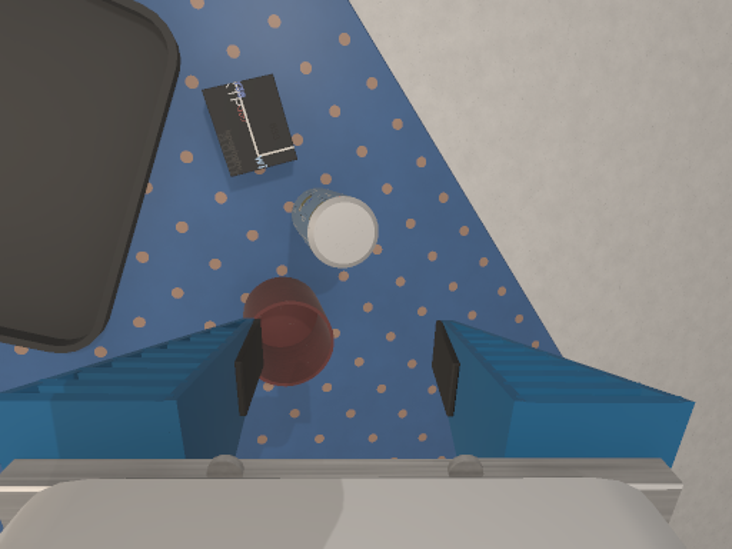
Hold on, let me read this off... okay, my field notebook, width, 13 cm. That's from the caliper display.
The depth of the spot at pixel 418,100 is 133.4 cm.
